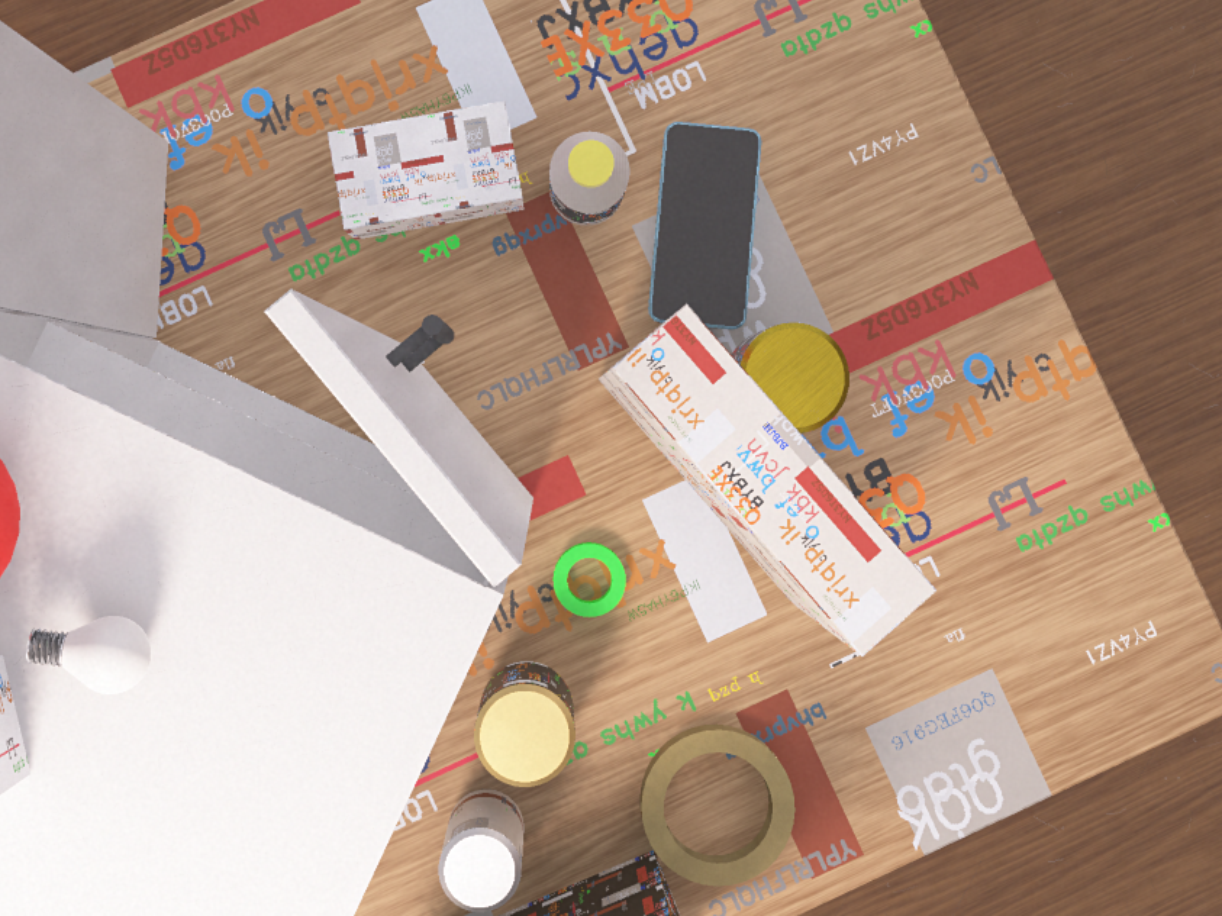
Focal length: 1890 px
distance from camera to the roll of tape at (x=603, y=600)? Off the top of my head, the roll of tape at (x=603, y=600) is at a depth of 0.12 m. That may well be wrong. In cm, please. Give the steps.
True size ~ 5.0 cm
Edge pixels: (554, 579), (625, 579)
Apparent size = 625 - 554 = 71 px
Depth = focal length * true size / apparent size = 1890 * 5.0 / 71 = 133.1 cm
